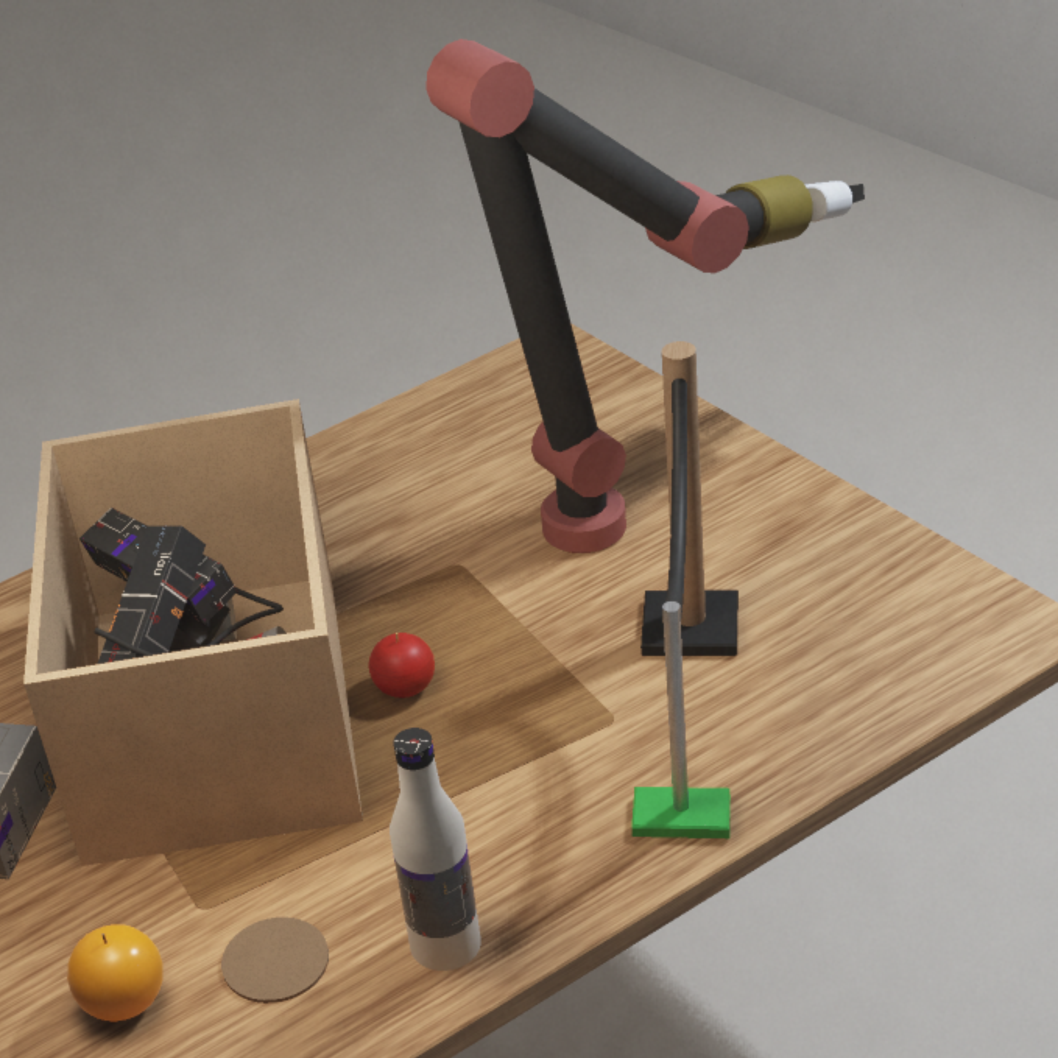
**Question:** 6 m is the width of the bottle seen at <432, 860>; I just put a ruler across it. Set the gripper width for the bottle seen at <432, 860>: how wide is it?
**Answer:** I think there's been a mix-up: it looks like 6 cm, not 6 m.

